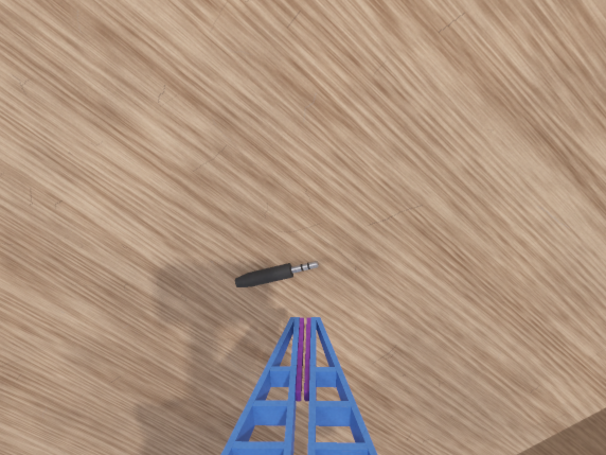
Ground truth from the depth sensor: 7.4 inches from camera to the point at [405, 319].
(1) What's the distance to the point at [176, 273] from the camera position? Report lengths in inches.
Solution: about 7.1 inches
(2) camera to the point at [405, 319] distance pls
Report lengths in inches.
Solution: 7.4 inches
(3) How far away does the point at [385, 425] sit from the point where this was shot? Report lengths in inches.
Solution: about 8.8 inches
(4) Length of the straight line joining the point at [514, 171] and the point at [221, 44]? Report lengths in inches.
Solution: about 4.4 inches
